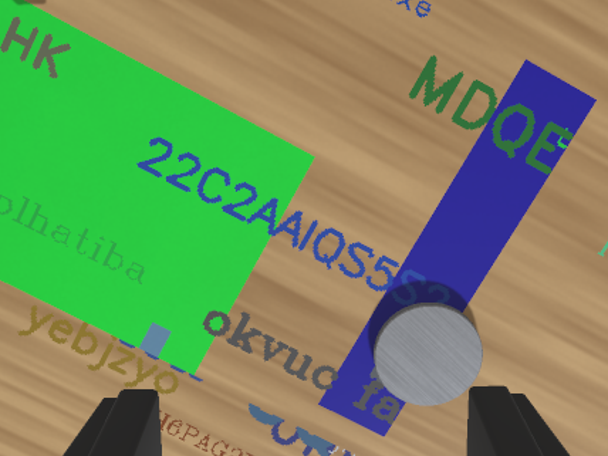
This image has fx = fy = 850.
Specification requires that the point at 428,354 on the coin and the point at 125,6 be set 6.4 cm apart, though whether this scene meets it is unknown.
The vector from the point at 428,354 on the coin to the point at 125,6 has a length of 8.2 cm.
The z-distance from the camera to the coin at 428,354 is 15.7 cm.
